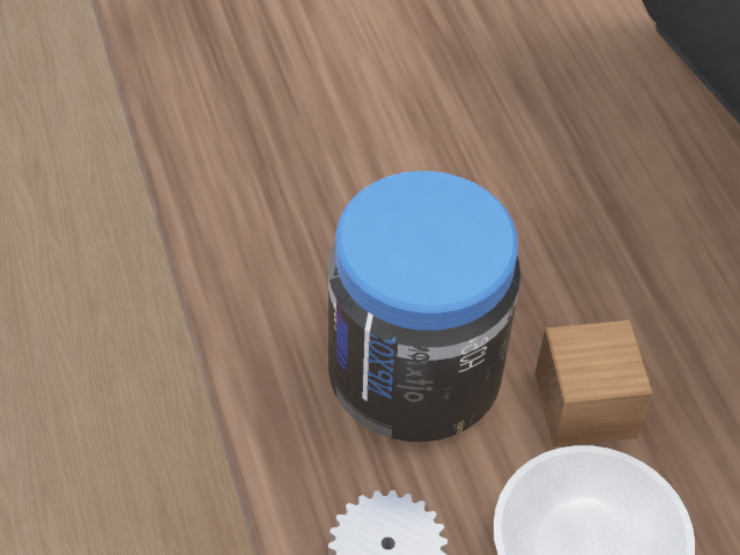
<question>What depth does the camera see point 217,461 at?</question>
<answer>approximately 1.24 m</answer>
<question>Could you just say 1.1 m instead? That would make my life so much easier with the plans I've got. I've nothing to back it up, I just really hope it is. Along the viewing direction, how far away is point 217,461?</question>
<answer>approximately 1.24 m</answer>
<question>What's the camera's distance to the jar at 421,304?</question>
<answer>approximately 0.477 m</answer>
